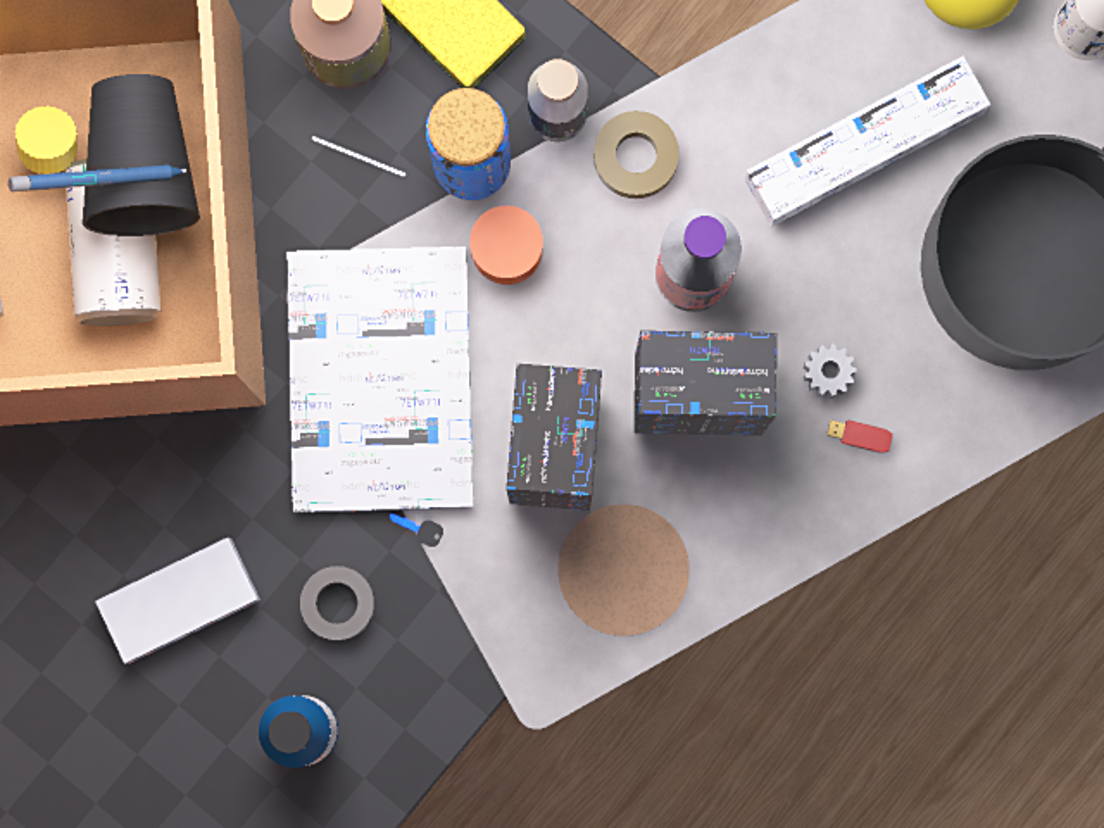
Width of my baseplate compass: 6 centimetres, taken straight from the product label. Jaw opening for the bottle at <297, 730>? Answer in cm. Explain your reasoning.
Depth ≈ 216.3 cm
Opposite edges: (259, 731), (337, 731)
Span in the image = 337 − 259 = 78 px
Focal length ≈ 2940 px
True span = depth × span in the image ÷ focal length = 216.3 × 78 ÷ 2940 = 5.7 cm
